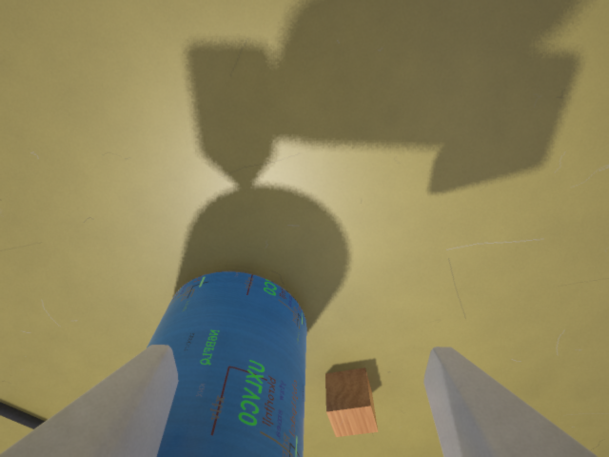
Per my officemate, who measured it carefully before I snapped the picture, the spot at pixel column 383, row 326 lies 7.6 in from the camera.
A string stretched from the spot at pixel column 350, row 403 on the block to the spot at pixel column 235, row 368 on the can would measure 3.8 in.
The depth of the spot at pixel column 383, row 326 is 7.6 in.
